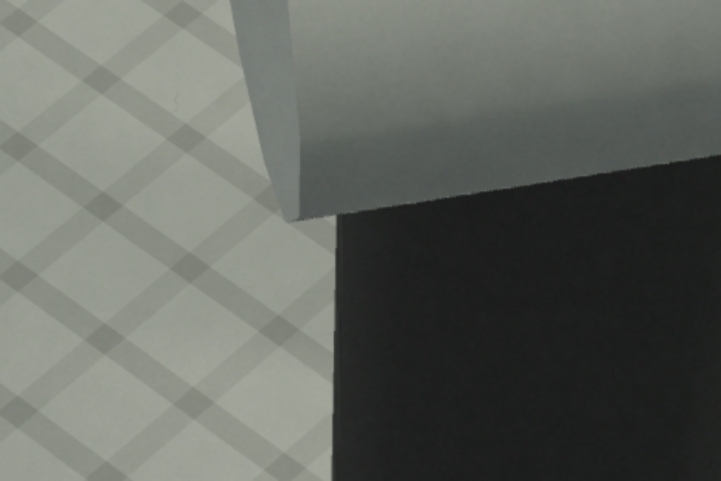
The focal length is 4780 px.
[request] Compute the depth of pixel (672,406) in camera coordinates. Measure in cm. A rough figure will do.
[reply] 59
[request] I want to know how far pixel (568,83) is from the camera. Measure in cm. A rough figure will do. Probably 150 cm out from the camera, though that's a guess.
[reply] 50
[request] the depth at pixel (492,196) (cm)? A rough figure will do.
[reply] 54
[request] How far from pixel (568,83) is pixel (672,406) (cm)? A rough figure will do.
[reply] 10
